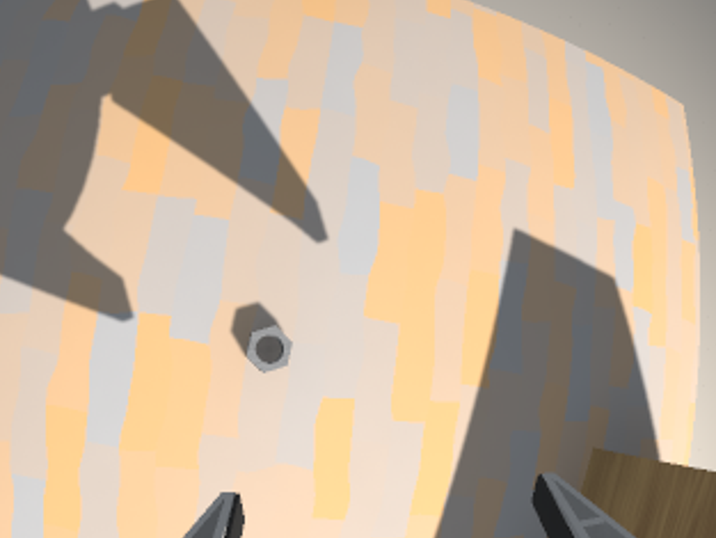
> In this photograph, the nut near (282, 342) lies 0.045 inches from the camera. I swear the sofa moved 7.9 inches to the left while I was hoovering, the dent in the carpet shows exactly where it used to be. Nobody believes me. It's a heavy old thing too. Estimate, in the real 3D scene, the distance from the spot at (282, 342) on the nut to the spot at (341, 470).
1.9 inches.
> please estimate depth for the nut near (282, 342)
It looks closer to 5.9 inches, so I'd double-check that 0.045 inches.
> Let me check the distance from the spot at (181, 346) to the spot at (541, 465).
5.5 inches.
